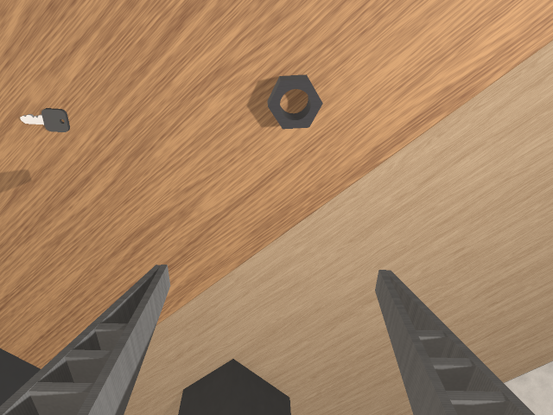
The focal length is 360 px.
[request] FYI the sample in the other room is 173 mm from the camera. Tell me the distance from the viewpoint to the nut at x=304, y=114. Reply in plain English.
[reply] That's 297 mm.
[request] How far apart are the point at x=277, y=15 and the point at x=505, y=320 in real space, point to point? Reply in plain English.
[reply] That's roughly 1863 mm.
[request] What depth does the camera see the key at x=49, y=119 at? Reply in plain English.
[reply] The camera is 304 mm from the key at x=49, y=119.
